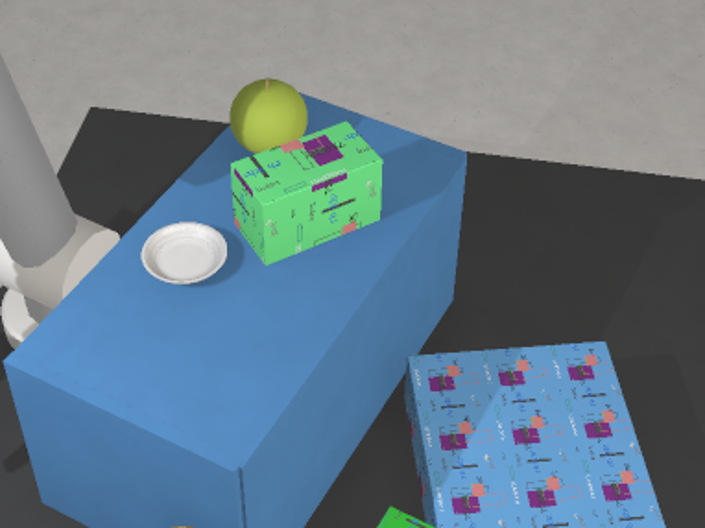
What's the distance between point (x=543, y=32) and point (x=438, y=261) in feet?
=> 7.2 feet
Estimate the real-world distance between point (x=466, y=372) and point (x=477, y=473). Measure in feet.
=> 0.4 feet
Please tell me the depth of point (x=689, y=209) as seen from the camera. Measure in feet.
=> 5.3 feet
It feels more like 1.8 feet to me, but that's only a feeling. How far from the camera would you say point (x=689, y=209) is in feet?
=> 5.3 feet
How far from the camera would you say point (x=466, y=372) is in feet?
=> 4.4 feet
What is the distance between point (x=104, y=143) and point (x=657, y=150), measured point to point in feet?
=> 5.8 feet
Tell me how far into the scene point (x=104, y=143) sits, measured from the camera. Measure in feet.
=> 5.5 feet
